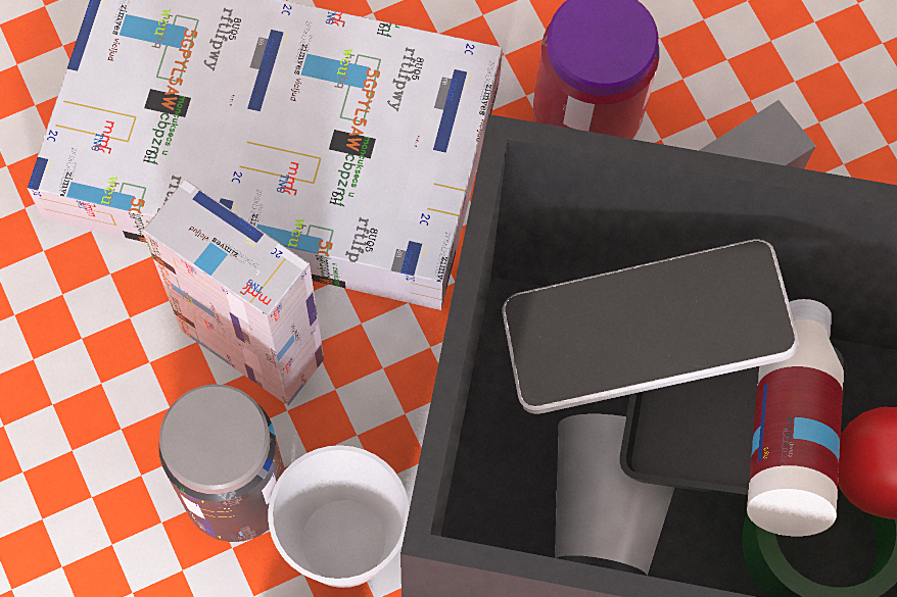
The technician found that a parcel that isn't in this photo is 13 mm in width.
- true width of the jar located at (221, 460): 67 mm
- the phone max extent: 159 mm
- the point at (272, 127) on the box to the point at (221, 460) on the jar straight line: 269 mm
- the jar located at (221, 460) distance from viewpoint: 1017 mm
